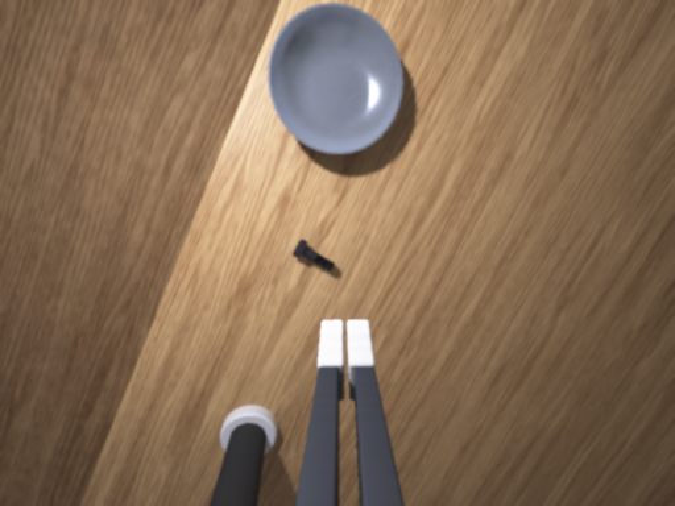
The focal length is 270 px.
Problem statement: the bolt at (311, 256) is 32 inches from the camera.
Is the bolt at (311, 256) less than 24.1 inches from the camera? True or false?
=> False.
